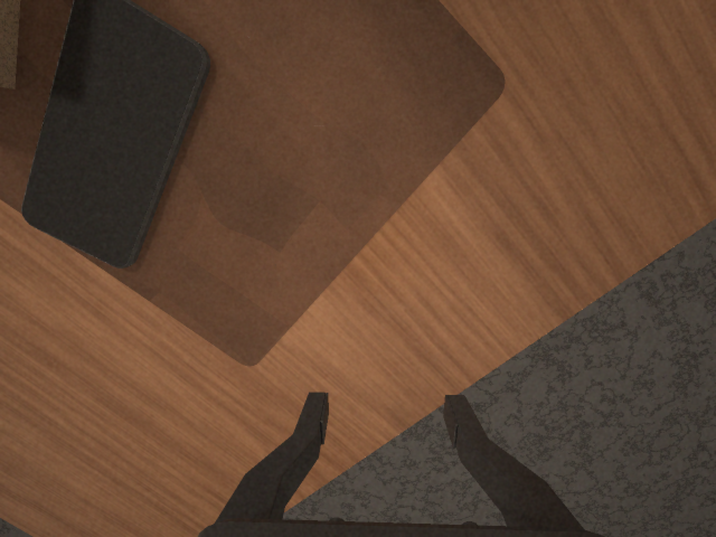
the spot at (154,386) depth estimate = 26.6 cm.
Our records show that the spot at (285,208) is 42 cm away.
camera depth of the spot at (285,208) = 42 cm.
